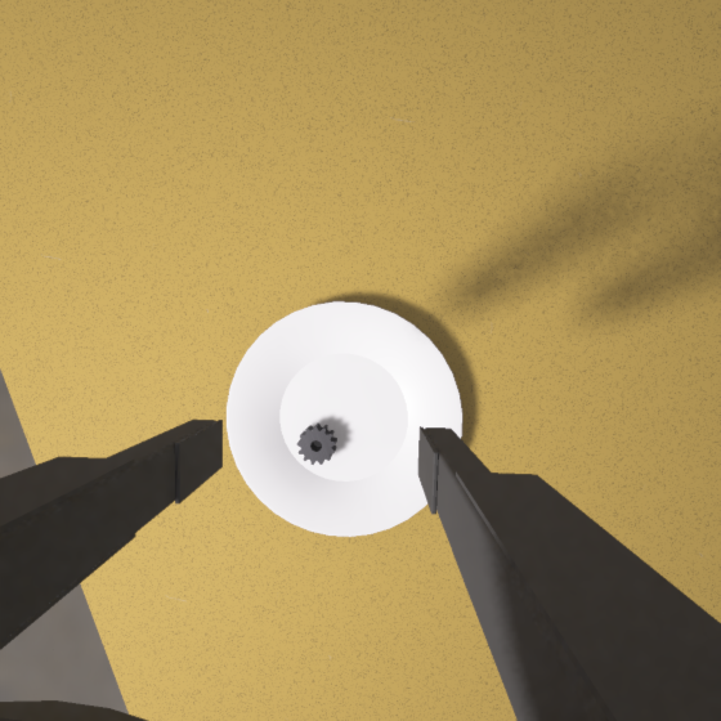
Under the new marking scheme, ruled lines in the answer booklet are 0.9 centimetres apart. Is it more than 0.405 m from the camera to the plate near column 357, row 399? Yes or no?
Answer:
No
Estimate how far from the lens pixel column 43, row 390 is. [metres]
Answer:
0.302
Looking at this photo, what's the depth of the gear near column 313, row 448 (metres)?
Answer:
0.276
